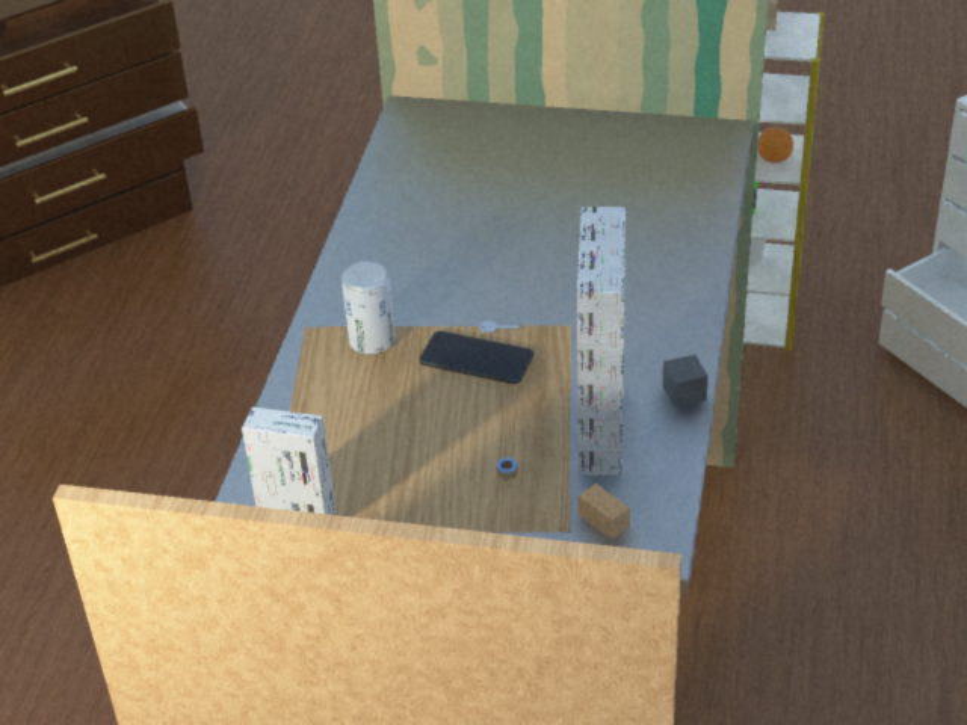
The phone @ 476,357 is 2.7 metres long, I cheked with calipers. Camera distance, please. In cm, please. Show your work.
2.7 metres can't be right, so I'll go by the picture.
Actual span ≈ 15.1 cm
Endpoints: (426, 347), (528, 367)
Apparent span = √((528 − 426)² + (367 − 347)²) = 104 px
Focal length ≈ 1750 px
Distance from the camera = focal length × actual span / apparent span = 1750 × 15.1 / 104 = 254.1 cm
